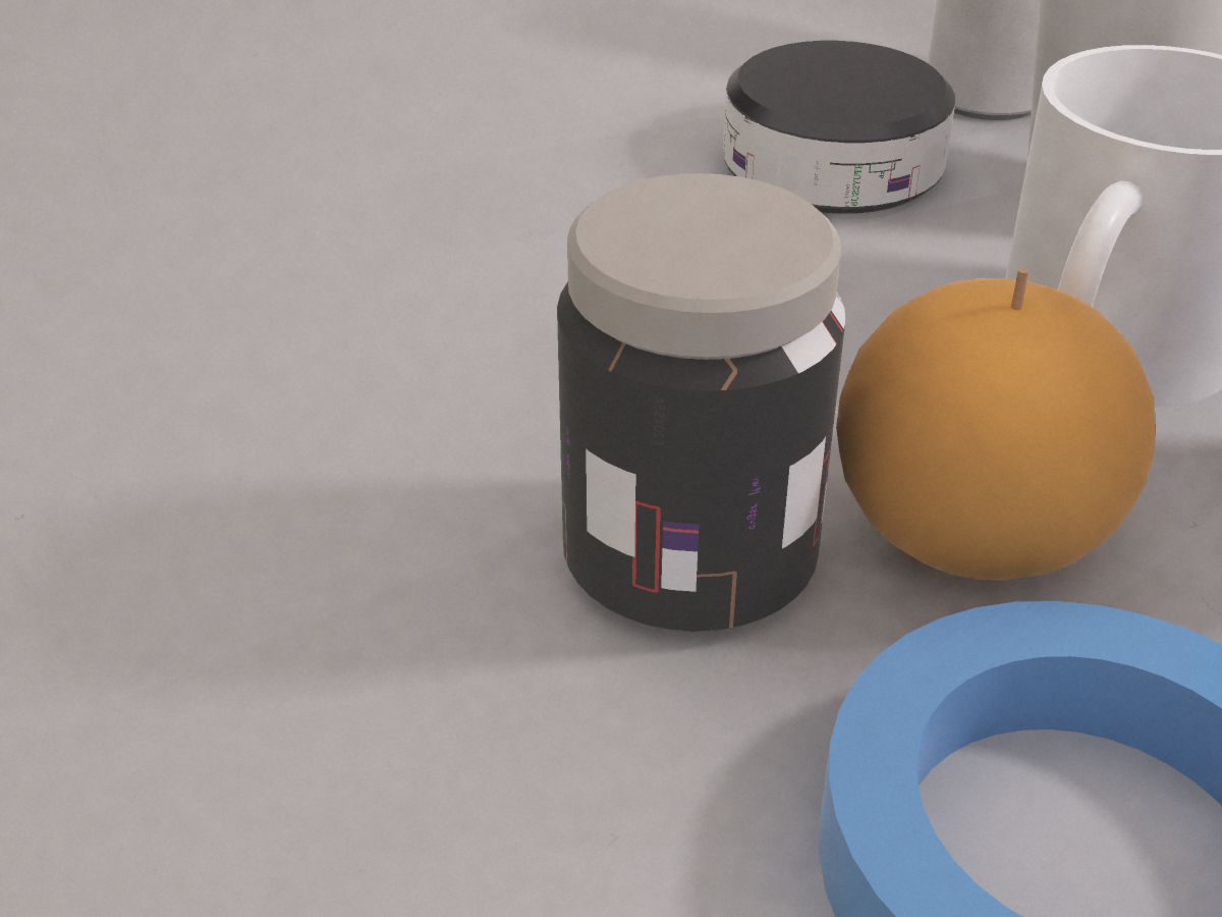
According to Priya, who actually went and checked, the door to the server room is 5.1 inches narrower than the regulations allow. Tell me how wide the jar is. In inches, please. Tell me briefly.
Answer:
The true width of the jar is 2.5 inches.
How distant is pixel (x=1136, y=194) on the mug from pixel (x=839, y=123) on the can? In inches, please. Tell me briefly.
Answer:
From pixel (x=839, y=123) on the can to pixel (x=1136, y=194) on the mug it is 5.6 inches.
